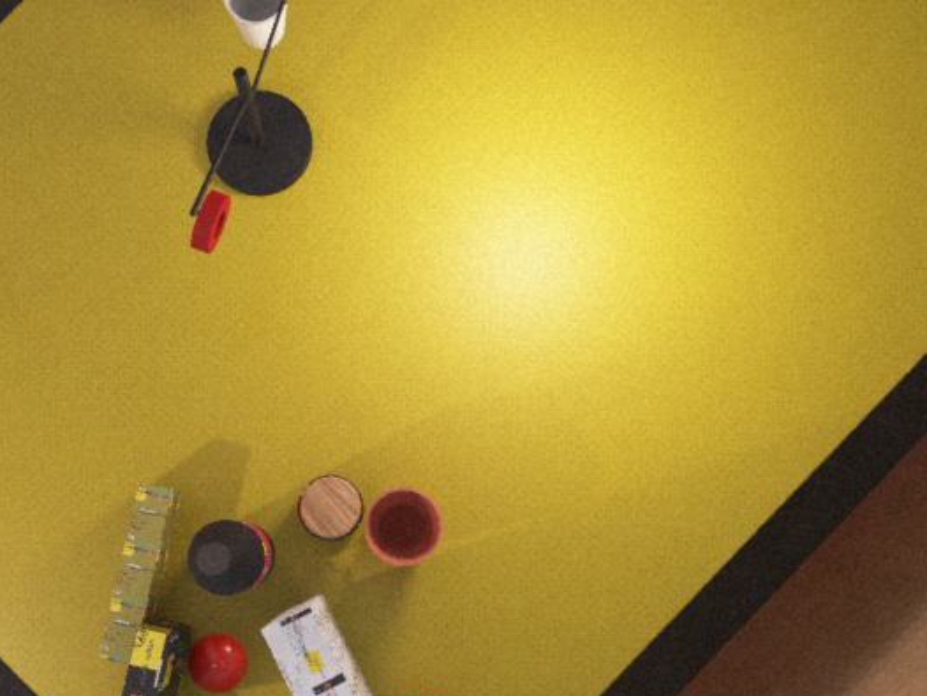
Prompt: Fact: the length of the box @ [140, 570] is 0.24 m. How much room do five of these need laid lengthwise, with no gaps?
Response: 1.2 m

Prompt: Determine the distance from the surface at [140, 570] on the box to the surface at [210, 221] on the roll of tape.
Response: 0.48 m

